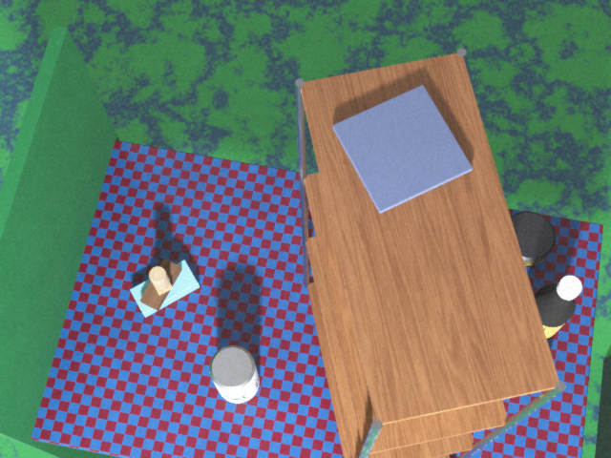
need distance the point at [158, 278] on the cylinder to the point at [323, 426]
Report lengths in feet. 1.1
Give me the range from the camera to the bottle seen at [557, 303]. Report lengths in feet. 4.4
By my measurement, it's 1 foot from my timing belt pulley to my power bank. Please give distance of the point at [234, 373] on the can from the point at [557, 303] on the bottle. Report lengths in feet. 1.5
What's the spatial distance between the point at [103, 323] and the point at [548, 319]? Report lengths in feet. 2.3
